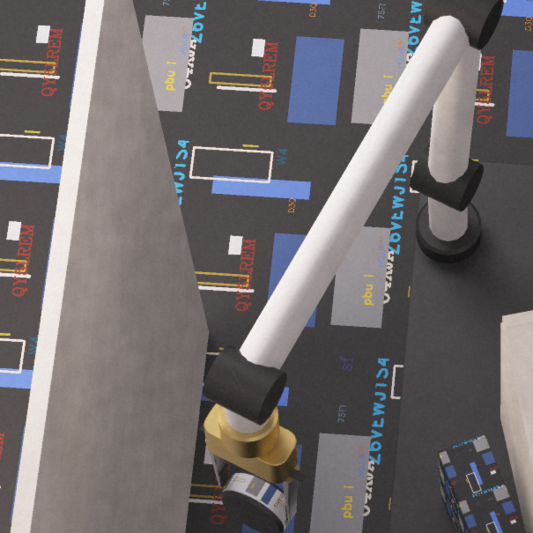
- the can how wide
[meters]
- Approx. 0.08 m.
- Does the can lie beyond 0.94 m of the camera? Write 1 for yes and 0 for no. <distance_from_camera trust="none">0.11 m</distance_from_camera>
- 1
